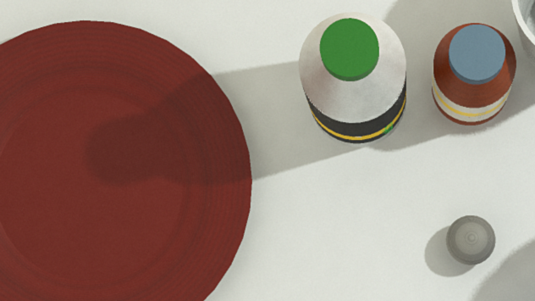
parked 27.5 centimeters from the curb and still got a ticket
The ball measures 2.8 centimeters across.
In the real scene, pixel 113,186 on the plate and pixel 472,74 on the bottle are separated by 23.5 centimeters, point to point.
